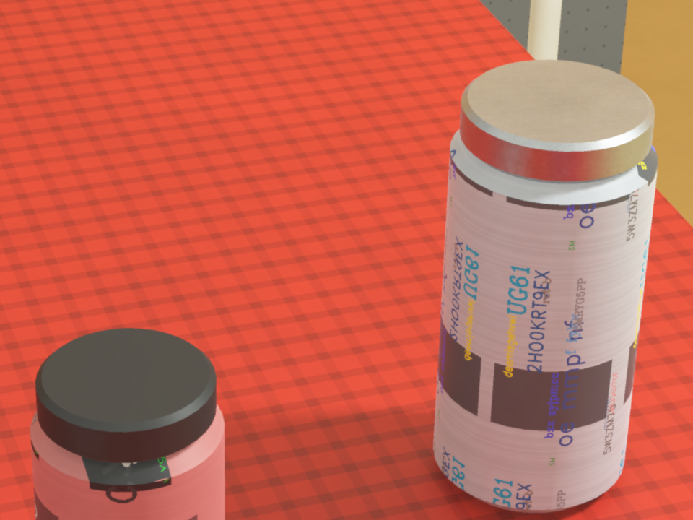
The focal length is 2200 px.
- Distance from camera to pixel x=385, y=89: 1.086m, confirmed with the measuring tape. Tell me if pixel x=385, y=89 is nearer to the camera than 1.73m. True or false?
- true
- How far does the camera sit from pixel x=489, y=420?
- 0.776m
